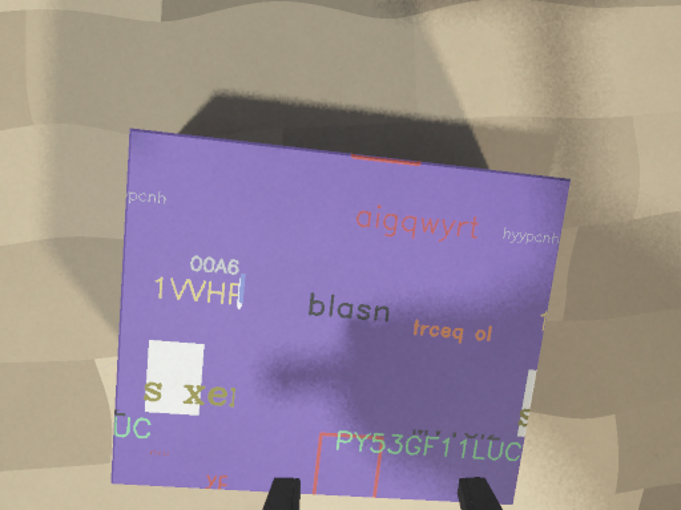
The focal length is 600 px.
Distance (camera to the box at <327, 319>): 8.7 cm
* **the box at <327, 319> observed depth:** 8.7 cm
